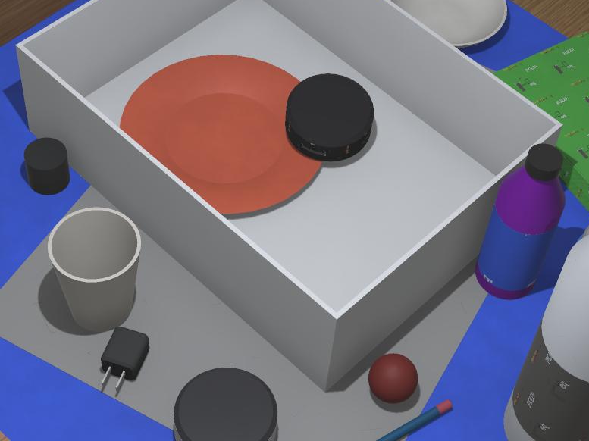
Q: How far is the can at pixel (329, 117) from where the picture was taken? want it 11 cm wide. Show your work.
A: Real size ~ 8.4 cm
Edges: (286, 117), (373, 117)
Size in pixels = 373 - 286 = 87 px
Focal length ~ 1280 px
Distance = focal length * real size / size in pixels = 1280 * 8.4 / 87 = 123.6 cm
